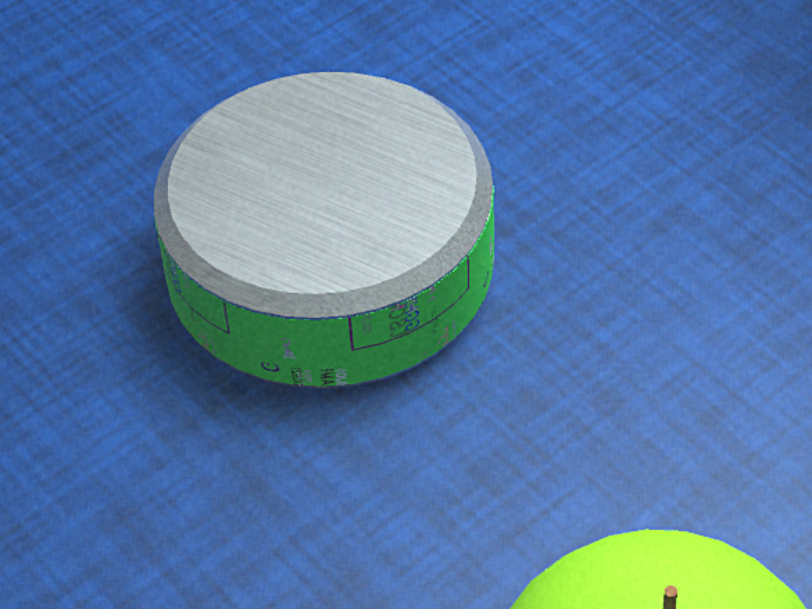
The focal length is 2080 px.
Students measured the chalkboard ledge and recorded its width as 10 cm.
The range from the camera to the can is 50.6 cm.
